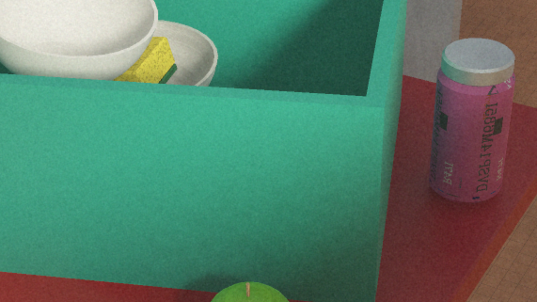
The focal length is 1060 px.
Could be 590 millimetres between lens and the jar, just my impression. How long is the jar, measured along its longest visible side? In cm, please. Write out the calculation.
Depth ≈ 85.1 cm
Endpoints: (459, 203), (481, 38)
Size in pixels = sqrt((481 - 459)^2 + (203 - 38)^2) = 166 px
Physical size = depth * size in pixels / focal length = 85.1 * 166 / 1060 = 13.3 cm
